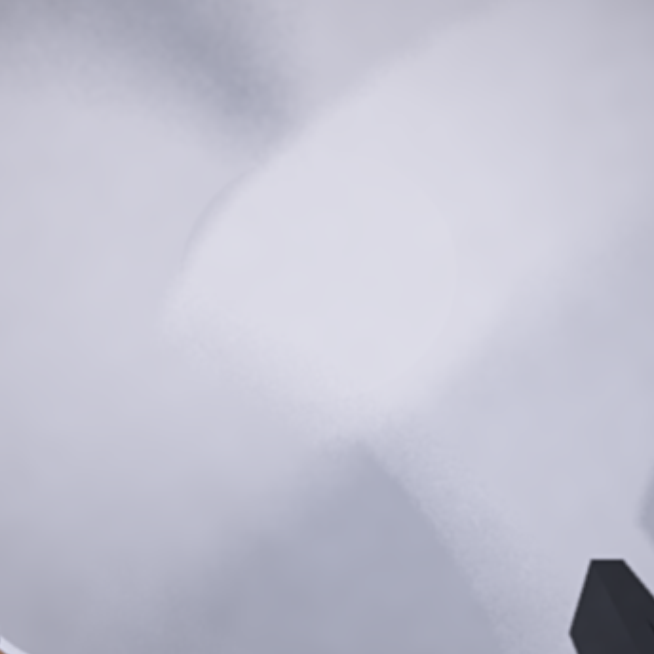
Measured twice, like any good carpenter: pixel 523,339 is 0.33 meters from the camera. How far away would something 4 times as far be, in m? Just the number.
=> 1.32
